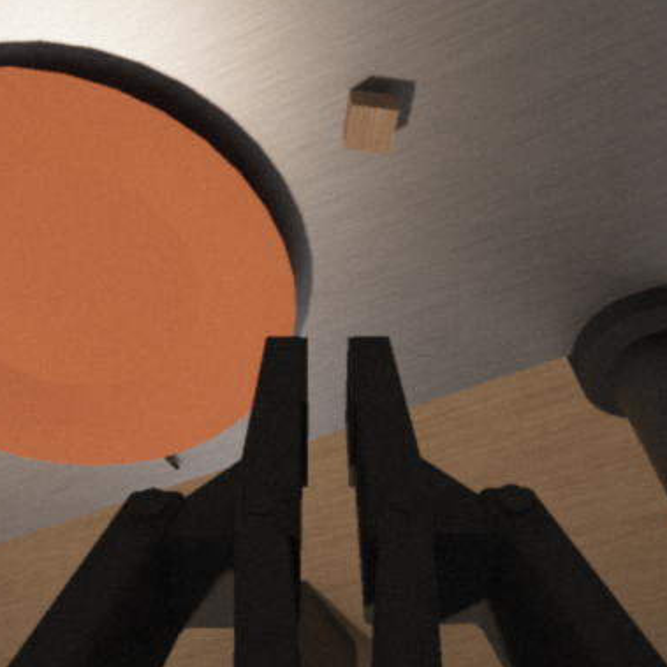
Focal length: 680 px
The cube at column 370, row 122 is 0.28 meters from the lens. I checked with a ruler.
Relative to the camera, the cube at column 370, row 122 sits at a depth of 0.28 meters.
